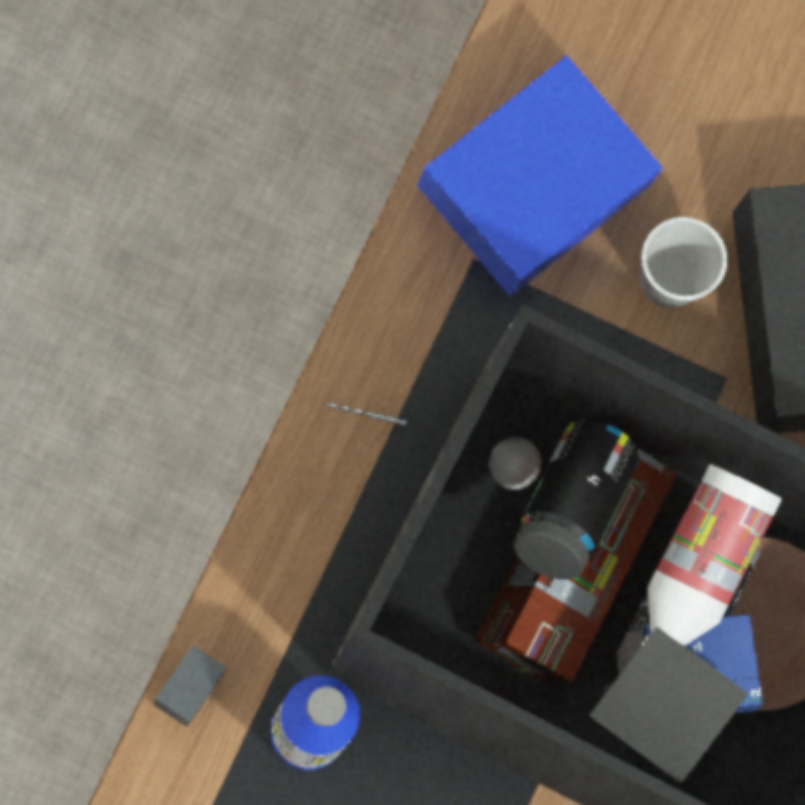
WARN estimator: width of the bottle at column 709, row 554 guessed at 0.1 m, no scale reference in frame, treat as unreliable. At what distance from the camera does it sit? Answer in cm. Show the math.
Real size ≈ 6.0 cm
Edges: (670, 543), (739, 577)
Apparent size = sqrt((739 - 670)^2 + (577 - 543)^2) = 77 px
Focal length ≈ 4360 px
Depth = focal length * real size / apparent size = 4360 * 6.0 / 77 = 339.7 cm
